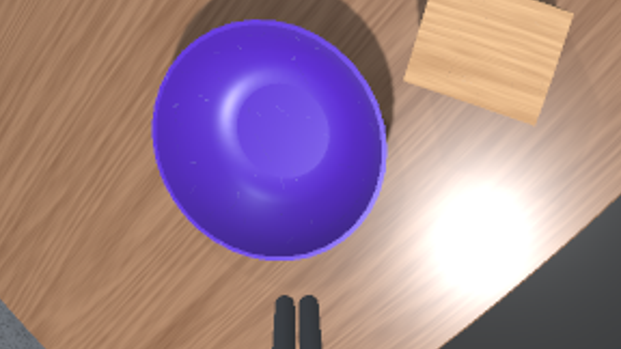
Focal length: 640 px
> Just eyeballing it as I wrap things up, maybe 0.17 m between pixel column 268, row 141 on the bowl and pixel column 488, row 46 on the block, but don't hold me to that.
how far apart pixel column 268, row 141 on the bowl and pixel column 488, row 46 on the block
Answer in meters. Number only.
0.184
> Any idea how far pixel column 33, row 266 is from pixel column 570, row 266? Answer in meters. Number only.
0.901
